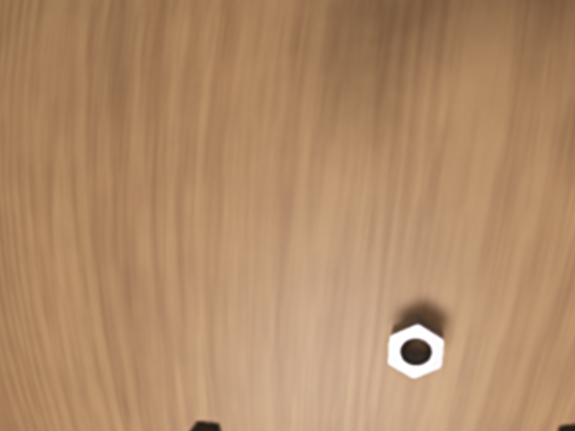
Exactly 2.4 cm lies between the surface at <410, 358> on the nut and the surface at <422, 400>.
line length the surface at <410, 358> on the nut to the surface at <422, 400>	2.4 cm
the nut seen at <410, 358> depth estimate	16.6 cm
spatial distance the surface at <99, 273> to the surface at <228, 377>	7.8 cm
